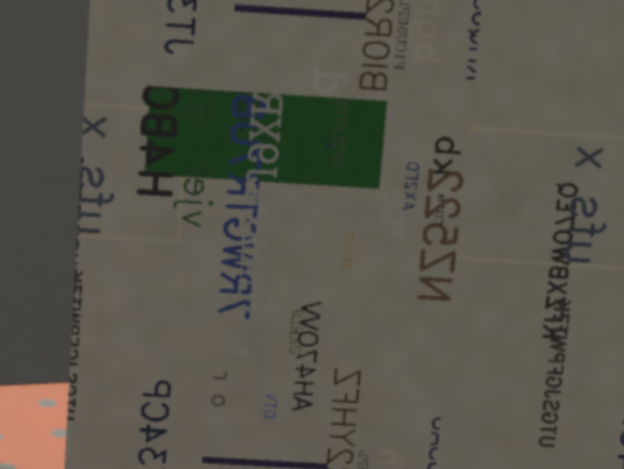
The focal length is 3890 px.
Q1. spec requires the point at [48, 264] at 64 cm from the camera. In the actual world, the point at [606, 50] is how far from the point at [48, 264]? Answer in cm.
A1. 32

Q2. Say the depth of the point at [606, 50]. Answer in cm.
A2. 43

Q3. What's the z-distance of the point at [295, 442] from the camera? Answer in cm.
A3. 45

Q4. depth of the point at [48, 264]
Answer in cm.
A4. 74

